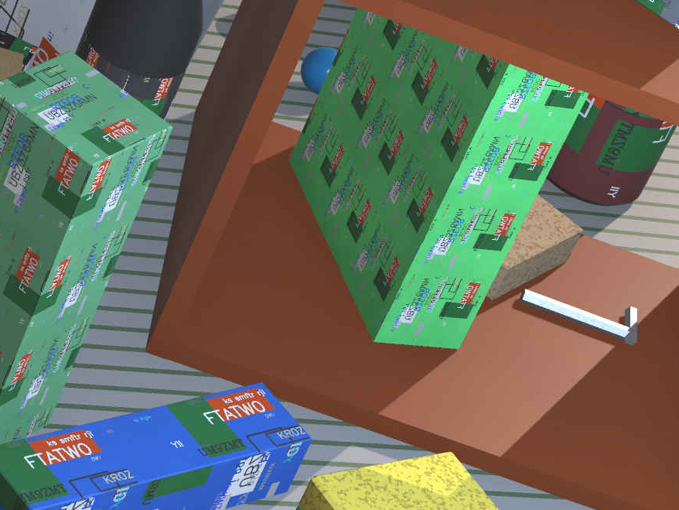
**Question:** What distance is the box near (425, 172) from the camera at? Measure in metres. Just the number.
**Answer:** 1.74

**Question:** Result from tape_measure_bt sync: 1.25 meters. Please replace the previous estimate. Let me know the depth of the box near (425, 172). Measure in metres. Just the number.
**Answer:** 1.25

